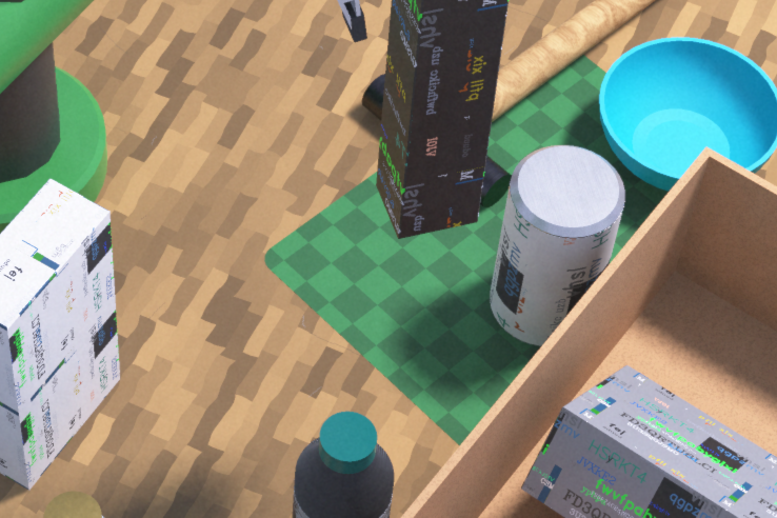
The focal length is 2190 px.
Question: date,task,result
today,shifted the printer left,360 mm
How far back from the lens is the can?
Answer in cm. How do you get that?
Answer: Physical size ≈ 6.4 cm
Edge pixels: (501, 232), (610, 259)
Apparent size = √((610 - 501)² + (259 - 232)²) = 112 px
Depth = focal length × physical size / apparent size = 2190 × 6.4 / 112 = 125.1 cm
